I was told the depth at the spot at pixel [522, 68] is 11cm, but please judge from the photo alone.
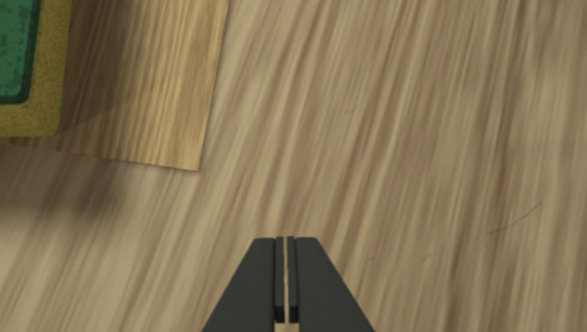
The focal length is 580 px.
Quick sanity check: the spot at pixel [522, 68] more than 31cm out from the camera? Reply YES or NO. NO
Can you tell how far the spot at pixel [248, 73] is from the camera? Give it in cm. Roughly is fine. roughly 23cm
